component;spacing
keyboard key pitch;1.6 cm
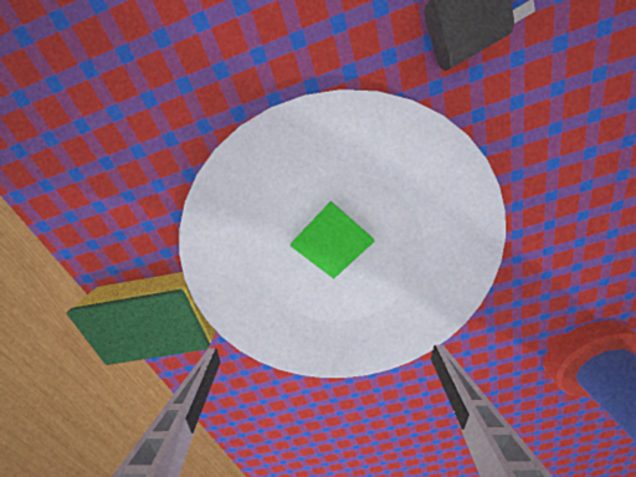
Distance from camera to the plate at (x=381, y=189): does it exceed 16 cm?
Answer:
yes
